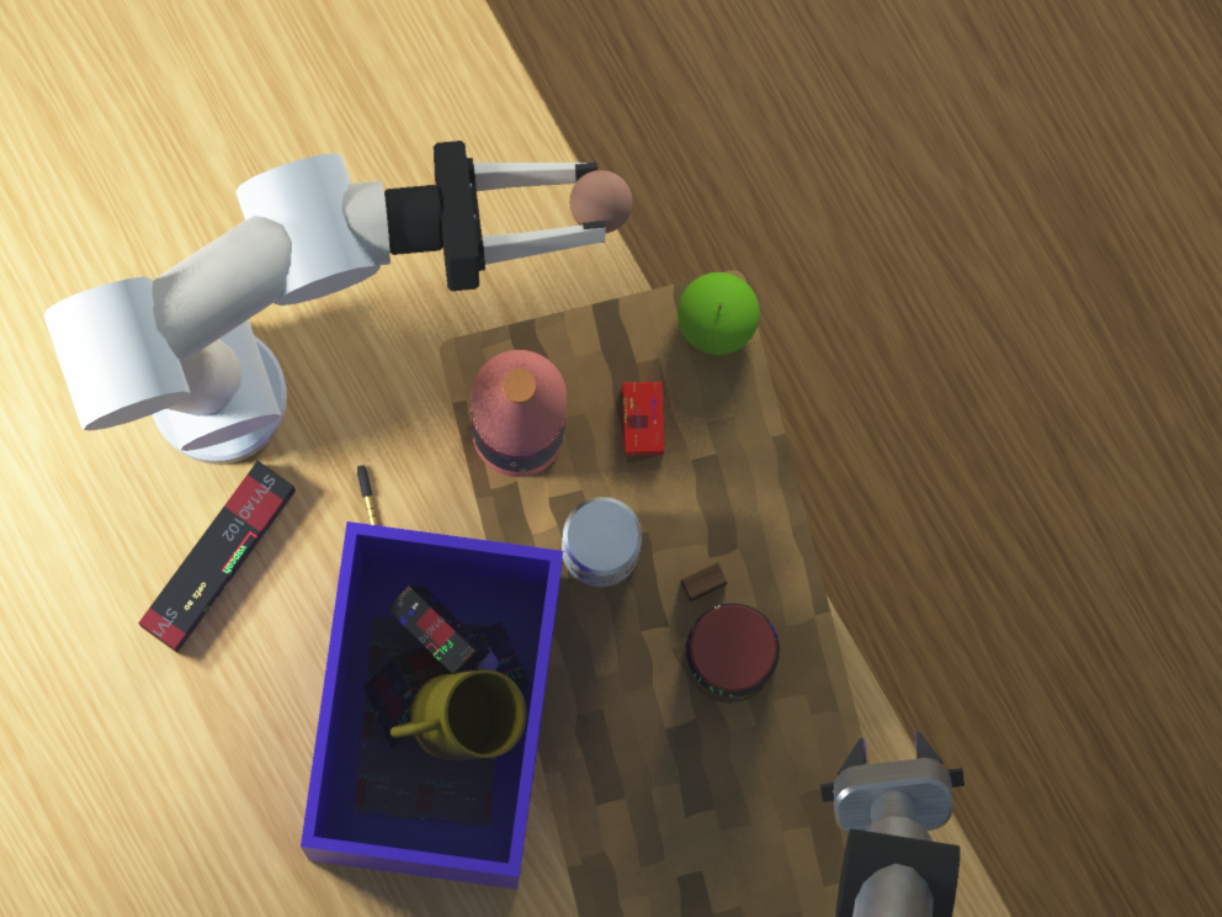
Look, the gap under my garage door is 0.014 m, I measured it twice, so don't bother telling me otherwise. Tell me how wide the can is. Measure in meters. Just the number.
0.07

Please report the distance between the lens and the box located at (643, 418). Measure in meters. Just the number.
5.27

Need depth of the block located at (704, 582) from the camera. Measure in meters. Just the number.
5.25

